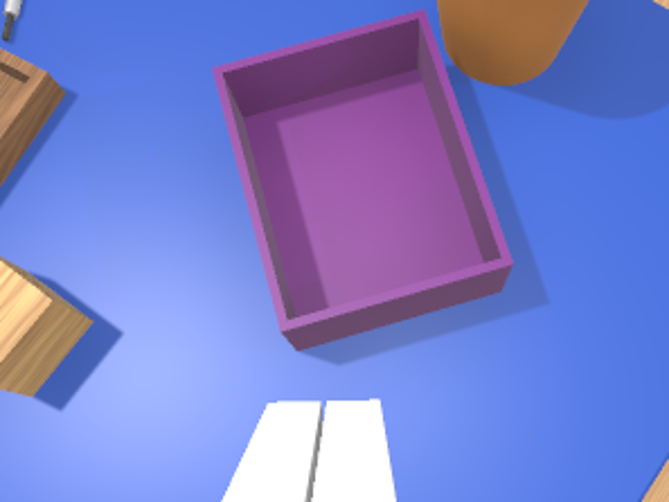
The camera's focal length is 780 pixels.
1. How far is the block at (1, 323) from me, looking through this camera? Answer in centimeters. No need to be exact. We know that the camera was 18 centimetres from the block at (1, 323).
18 centimetres
